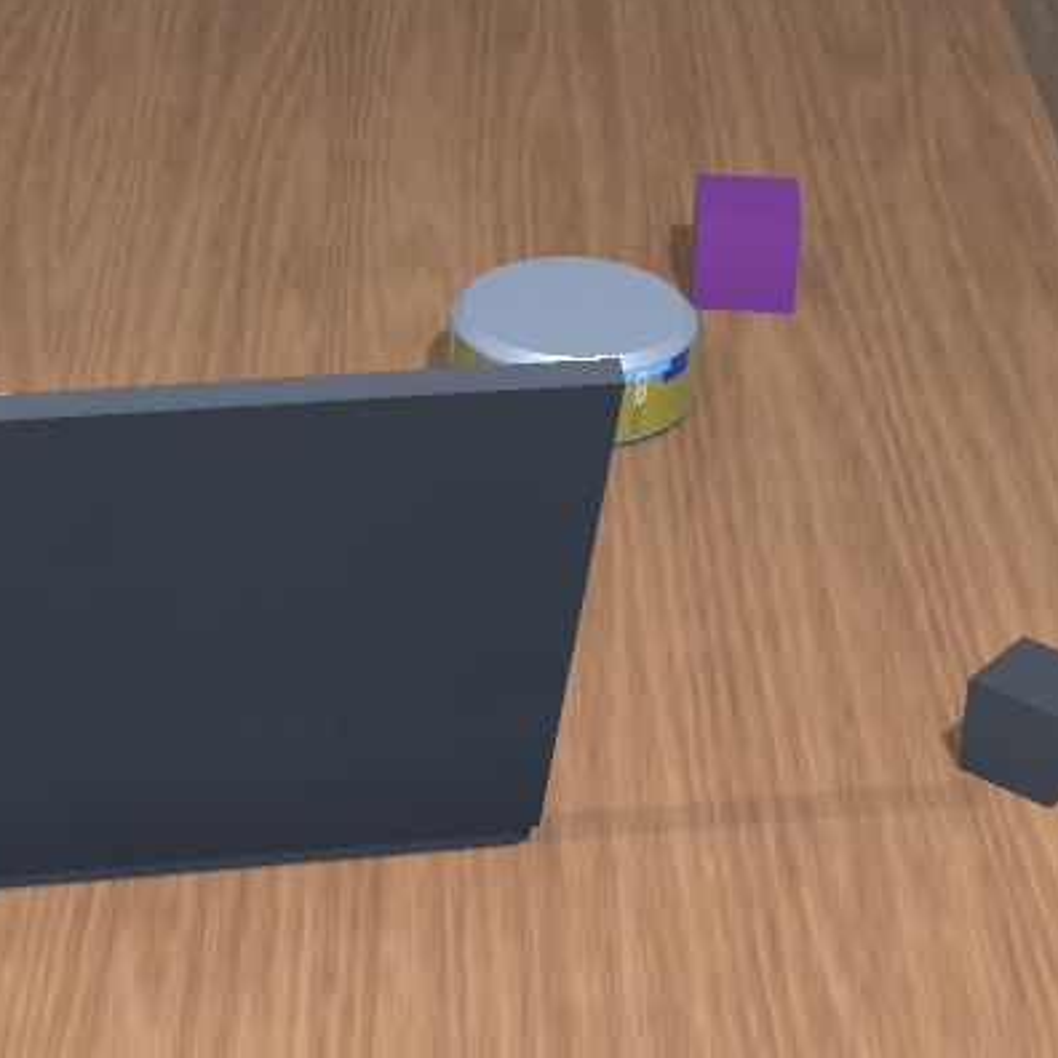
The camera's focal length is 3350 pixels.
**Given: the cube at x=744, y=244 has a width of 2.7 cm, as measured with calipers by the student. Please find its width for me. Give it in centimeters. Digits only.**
2.7

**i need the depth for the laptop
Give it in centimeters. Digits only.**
59.1

